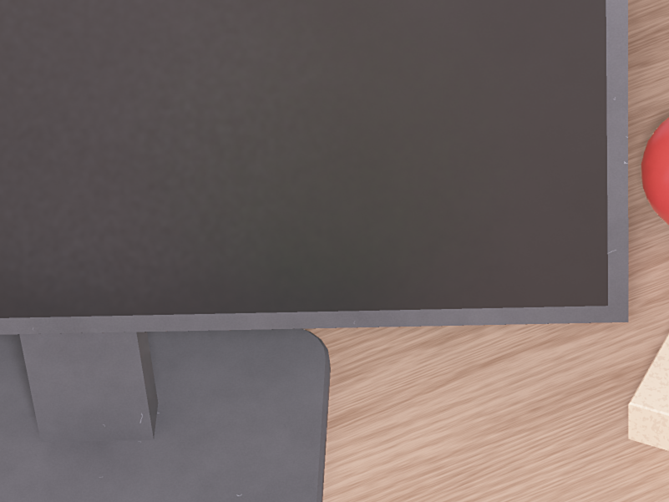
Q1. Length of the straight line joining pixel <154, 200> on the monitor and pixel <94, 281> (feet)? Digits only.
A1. 0.2

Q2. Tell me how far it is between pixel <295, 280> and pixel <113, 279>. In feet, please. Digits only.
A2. 0.3

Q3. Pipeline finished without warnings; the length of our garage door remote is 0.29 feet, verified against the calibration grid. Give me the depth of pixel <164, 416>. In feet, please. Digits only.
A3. 4.6

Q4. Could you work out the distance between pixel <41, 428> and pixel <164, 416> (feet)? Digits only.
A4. 0.2

